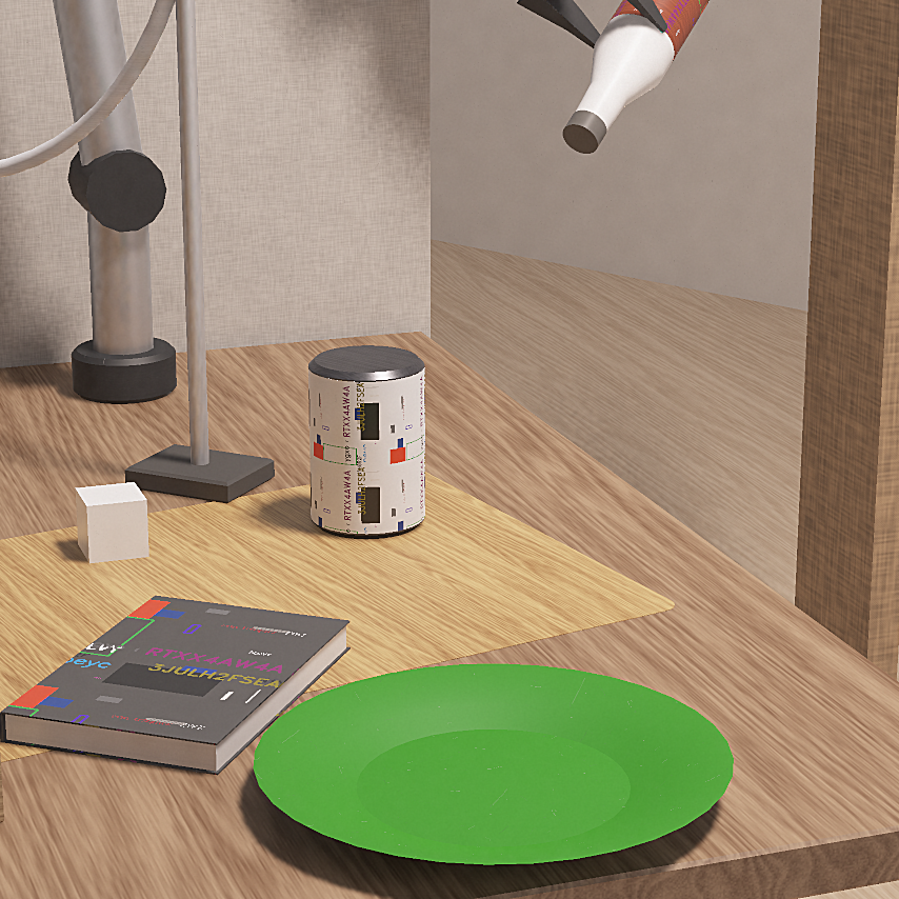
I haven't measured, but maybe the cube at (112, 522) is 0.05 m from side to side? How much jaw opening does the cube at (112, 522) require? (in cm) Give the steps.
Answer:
Depth: about 151.5 cm
Edge pixels: (77, 525), (146, 520)
Apparent size = sqrt((146 - 77)^2 + (525 - 520)^2) = 69 px
Focal length: about 2450 px
Real size = depth * apparent size / focal length = 151.5 * 69 / 2450 = 4.3 cm
